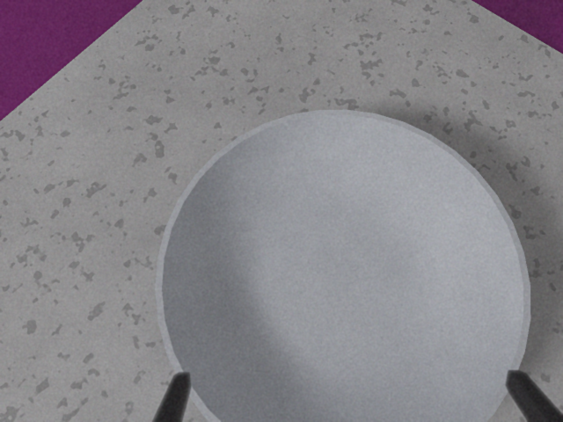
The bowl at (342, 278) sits 22.7 cm from the camera.
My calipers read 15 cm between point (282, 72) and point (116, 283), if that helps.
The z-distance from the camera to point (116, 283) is 22.7 cm.
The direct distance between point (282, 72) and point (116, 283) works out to 15 cm.
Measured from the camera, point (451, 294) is 21.3 cm away.
